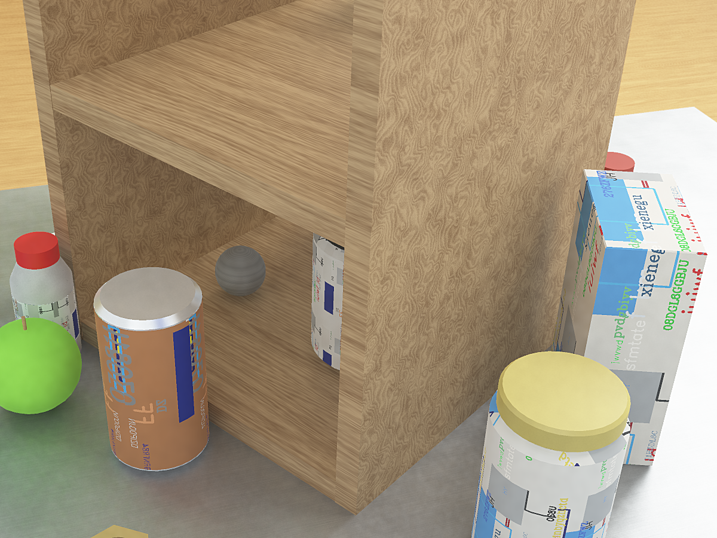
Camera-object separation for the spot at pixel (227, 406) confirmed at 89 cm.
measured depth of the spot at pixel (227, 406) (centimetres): 89
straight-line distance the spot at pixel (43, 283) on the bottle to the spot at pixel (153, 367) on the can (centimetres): 18.5
